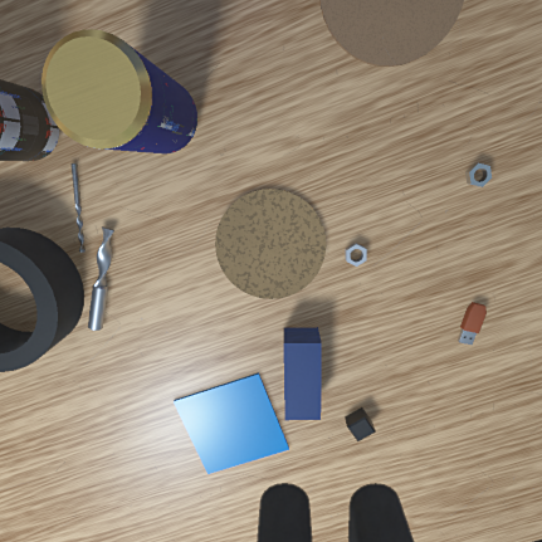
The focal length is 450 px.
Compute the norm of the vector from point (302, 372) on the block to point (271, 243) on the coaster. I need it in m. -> 0.108
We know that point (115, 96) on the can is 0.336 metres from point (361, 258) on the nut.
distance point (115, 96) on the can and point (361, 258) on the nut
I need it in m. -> 0.336
